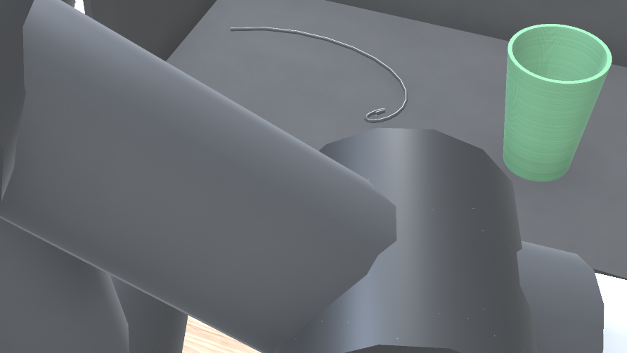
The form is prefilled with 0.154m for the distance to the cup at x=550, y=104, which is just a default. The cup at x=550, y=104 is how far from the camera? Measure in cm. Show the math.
True size ≈ 11.4 cm
Edges: (553, 179), (560, 24)
Size in pixels = √((560 − 553)² + (179 − 24)²) = 155 px
Focal length ≈ 1040 px
Distance from the camera = focal length × true size / size in pixels = 1040 × 11.4 / 155 = 76.5 cm
